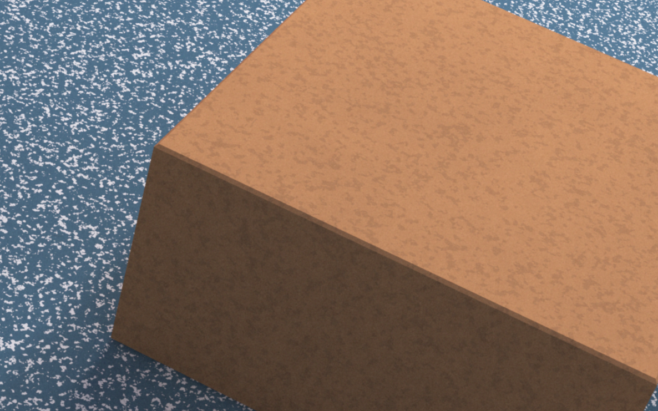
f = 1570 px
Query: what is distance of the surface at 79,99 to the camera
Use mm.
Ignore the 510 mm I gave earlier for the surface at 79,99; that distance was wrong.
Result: 469 mm
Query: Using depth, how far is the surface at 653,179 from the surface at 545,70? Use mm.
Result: 48 mm
